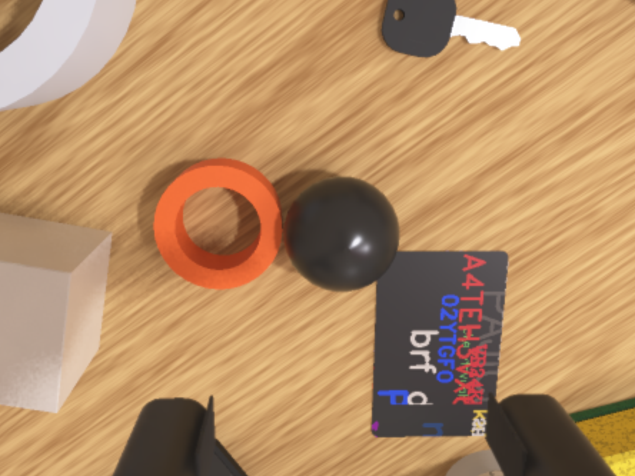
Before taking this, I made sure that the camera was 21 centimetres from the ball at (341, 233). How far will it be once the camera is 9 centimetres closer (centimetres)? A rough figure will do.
12 centimetres.
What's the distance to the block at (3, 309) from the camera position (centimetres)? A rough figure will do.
20 centimetres.
